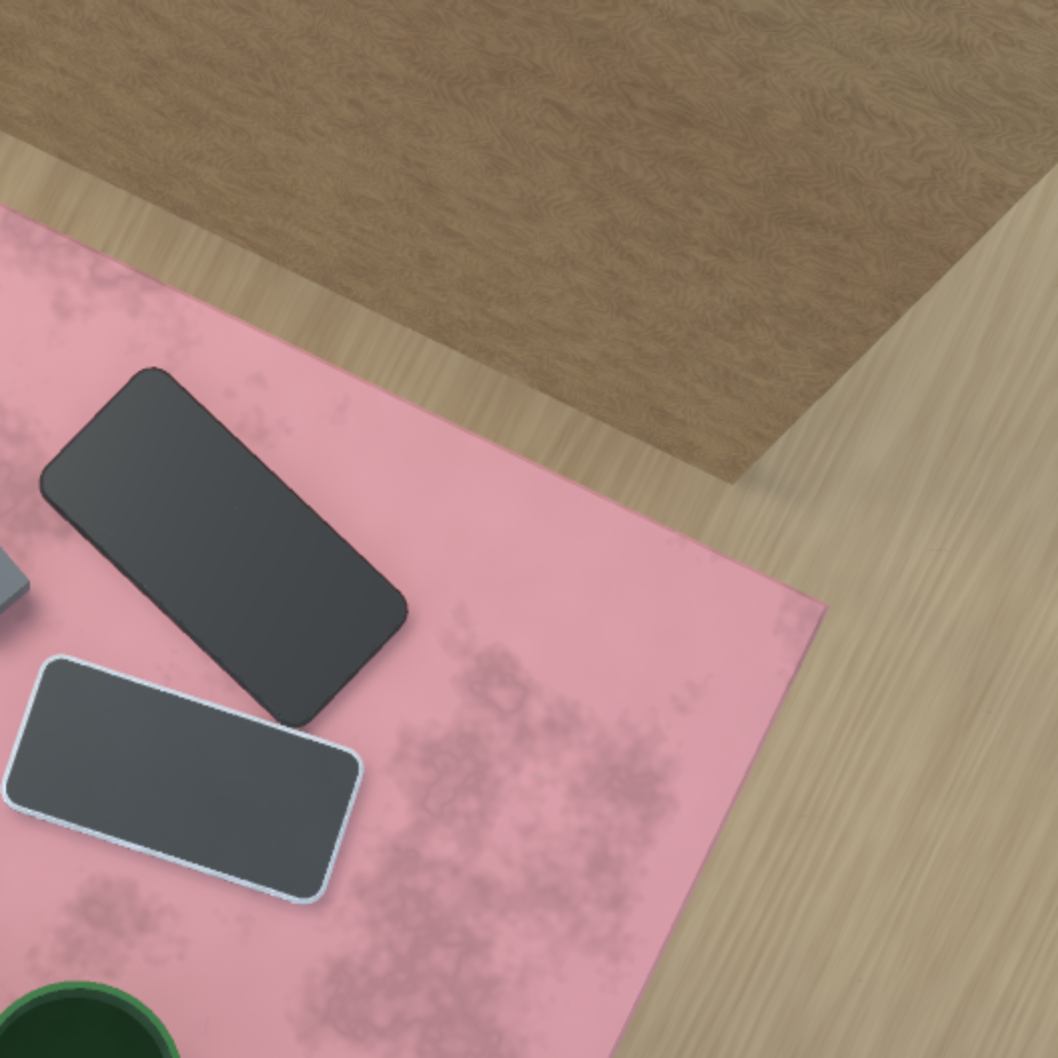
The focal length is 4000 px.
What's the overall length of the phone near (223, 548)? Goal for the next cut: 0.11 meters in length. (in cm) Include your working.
Distance ≈ 167.4 cm
Opposite edges: (91, 421), (355, 672)
Size in pixels = sqrt((355 - 91)^2 + (672 - 421)^2) = 364 px
True size = distance * size in pixels / focal length = 167.4 * 364 / 4000 = 15.2 cm
